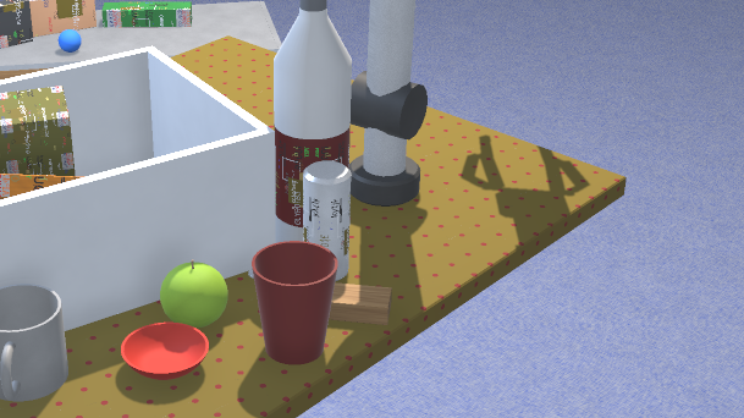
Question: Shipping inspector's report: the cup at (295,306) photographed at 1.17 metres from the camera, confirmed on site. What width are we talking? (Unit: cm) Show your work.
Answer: Distance: about 117.0 cm (as stated)
Edges: (257, 296), (330, 308)
Size in the image = sqrt((330 - 257)^2 + (308 - 296)^2) = 74 px
Focal length: about 1260 px
Actual size = distance * size in the image / focal length = 117.0 * 74 / 1260 = 6.9 cm
